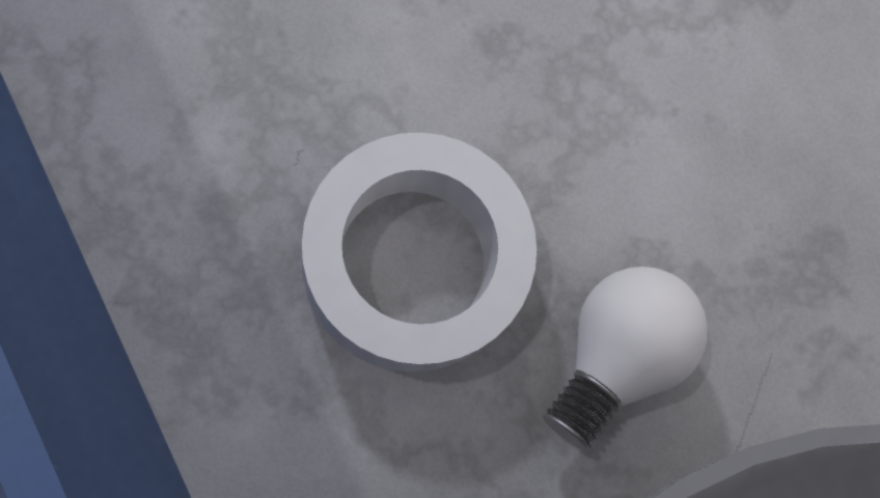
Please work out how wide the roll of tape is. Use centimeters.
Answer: approximately 4.8 cm
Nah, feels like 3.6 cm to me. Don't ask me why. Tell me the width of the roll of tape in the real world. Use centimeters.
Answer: approximately 4.8 cm
